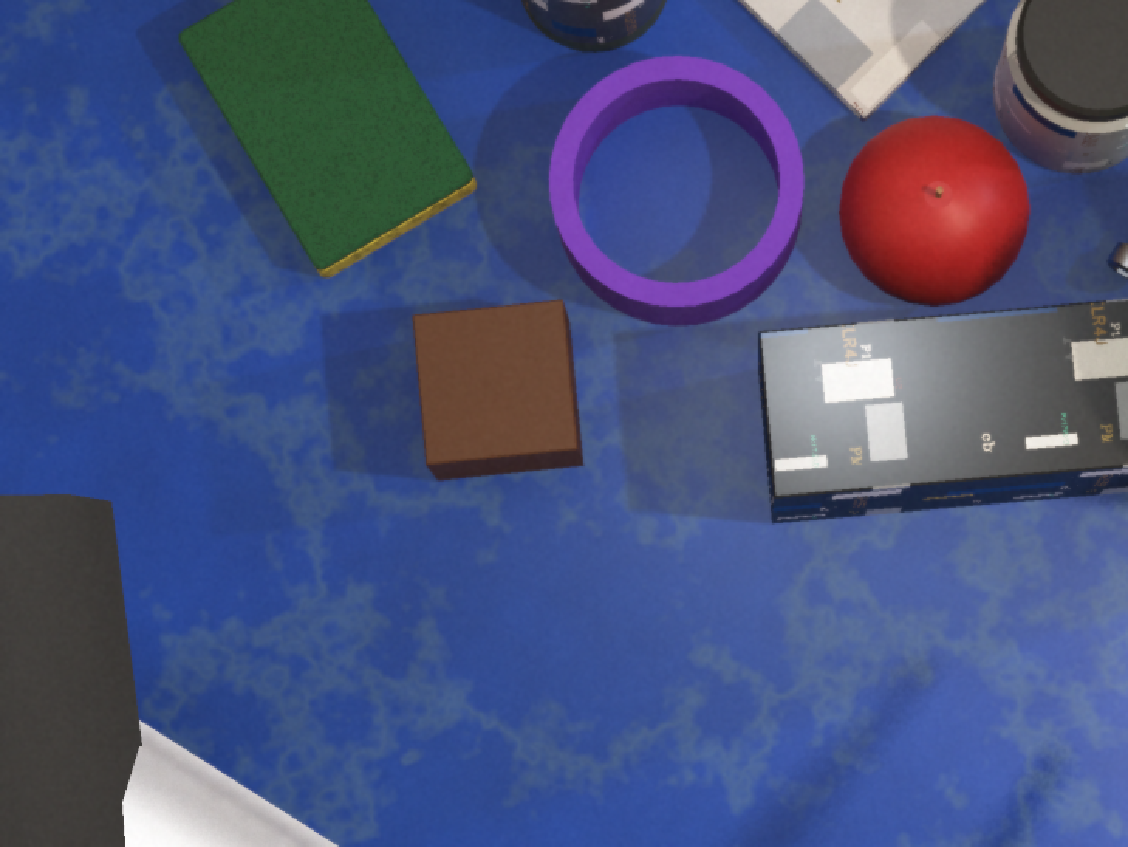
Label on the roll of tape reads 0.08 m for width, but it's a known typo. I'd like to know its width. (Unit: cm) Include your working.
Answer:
Depth ≈ 139.7 cm
Endpoints: (555, 221), (800, 160)
Size in the image = sqrt((800 - 555)^2 + (221 - 160)^2) = 252 px
Focal length ≈ 3810 px
Real size = depth * size in the image / focal length = 139.7 * 252 / 3810 = 9.2 cm
